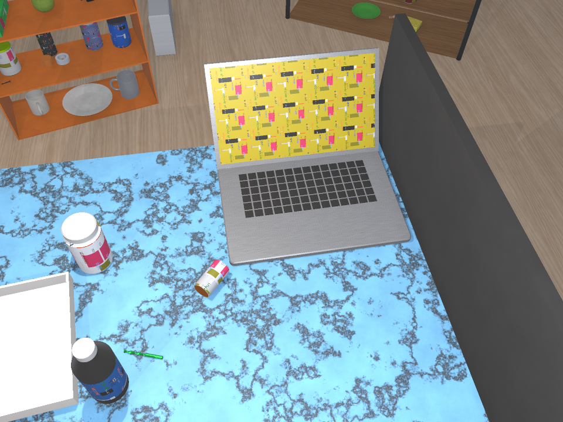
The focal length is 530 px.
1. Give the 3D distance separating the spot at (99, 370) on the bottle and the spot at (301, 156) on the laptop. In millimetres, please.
586 mm
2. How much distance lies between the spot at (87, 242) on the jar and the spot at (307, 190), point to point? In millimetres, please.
429 mm
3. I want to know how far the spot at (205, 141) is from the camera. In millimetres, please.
2098 mm
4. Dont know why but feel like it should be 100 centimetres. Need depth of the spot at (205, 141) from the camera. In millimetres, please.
2098 mm
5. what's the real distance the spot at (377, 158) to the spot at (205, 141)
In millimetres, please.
1117 mm
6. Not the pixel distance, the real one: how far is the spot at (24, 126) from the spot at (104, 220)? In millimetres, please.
1349 mm
